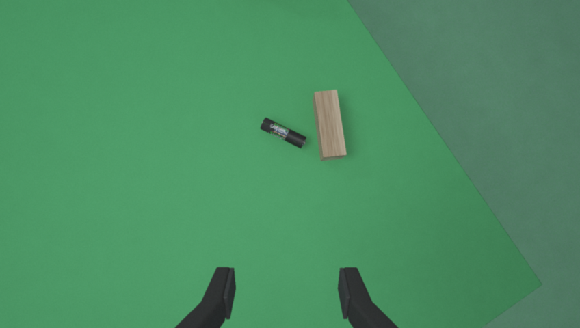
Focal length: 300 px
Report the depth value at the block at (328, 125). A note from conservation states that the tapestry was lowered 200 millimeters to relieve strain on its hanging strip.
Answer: 311 millimeters
